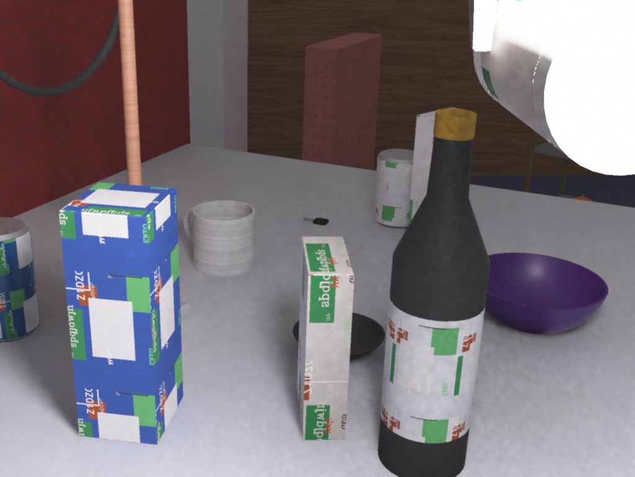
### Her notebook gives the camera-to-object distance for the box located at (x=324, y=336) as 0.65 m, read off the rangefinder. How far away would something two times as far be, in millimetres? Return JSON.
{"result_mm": 1300}

